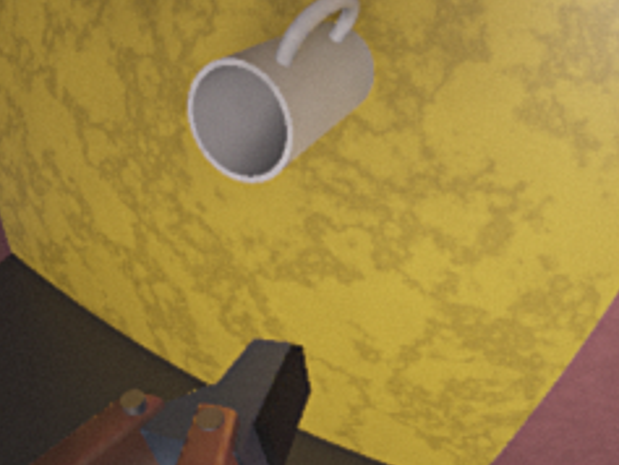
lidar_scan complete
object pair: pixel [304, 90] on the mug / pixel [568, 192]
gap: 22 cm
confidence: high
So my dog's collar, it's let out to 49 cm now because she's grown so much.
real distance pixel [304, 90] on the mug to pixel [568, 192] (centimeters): 22
